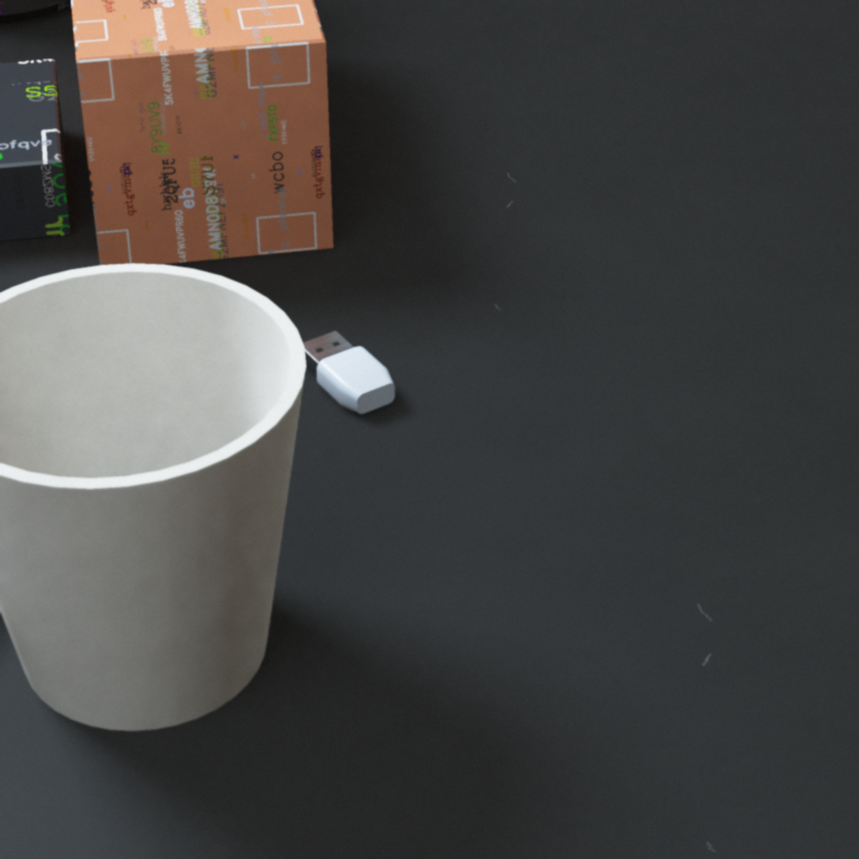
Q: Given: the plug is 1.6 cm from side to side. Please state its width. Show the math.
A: Physical size = 1.6 cm (your figure)
So the width is 1.6 cm.
